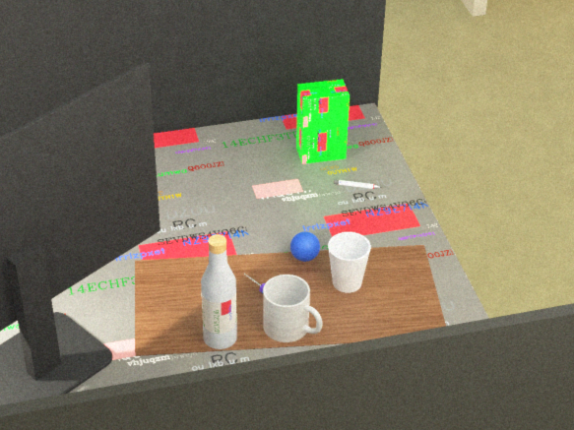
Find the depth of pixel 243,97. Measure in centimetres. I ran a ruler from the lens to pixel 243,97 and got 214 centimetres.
214

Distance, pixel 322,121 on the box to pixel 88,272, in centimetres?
52

